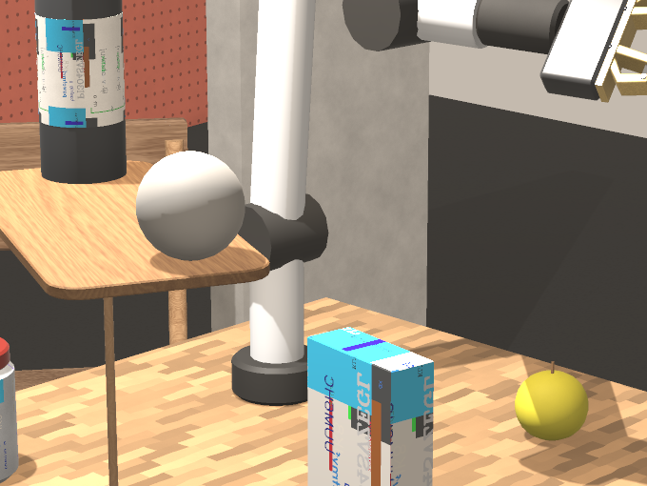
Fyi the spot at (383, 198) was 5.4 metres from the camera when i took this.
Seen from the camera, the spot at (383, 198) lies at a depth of 5.4 metres.
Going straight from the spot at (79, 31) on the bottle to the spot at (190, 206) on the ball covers 0.3 metres.
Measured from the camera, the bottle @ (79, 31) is 2.1 metres away.
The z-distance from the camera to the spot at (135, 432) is 2.6 metres.
